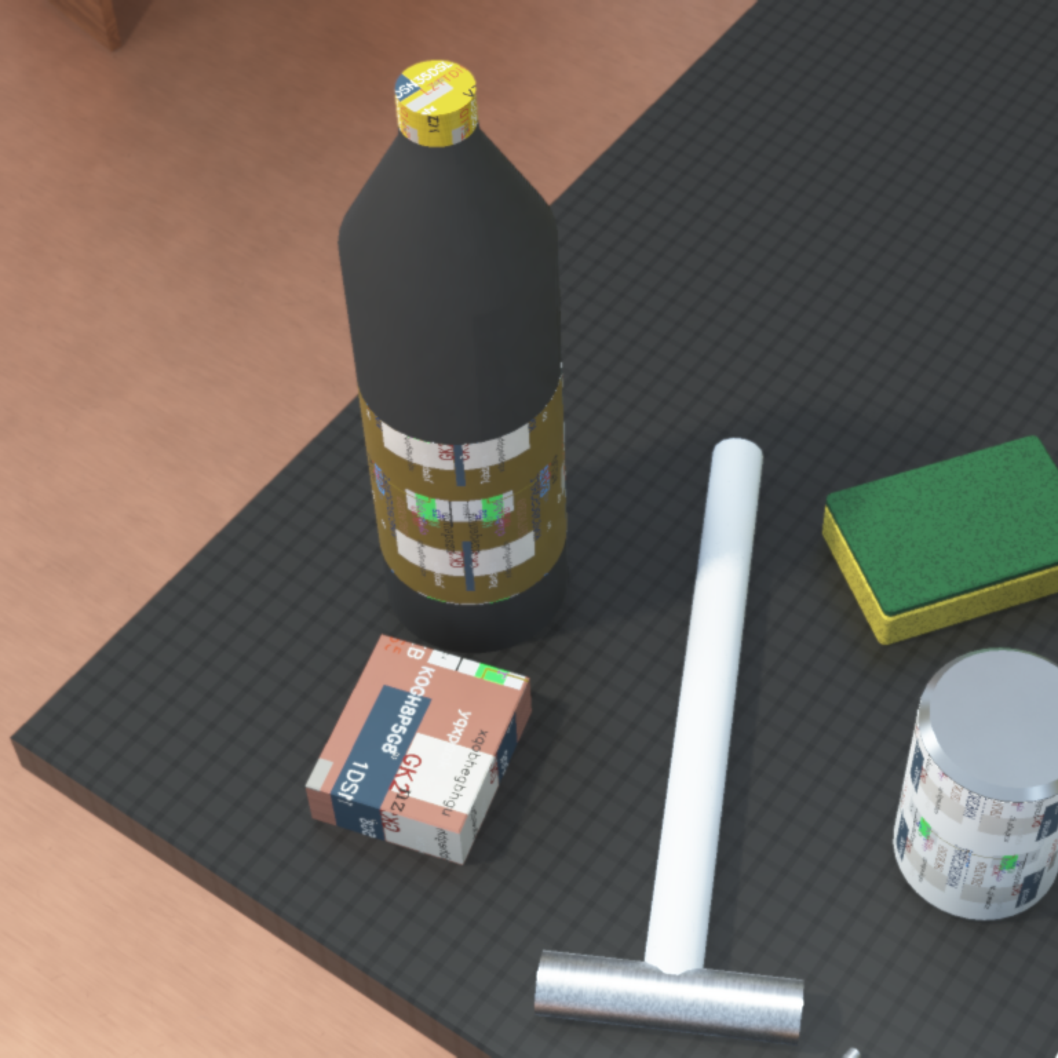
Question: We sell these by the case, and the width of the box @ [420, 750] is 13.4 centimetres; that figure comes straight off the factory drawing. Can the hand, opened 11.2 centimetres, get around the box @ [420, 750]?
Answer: No

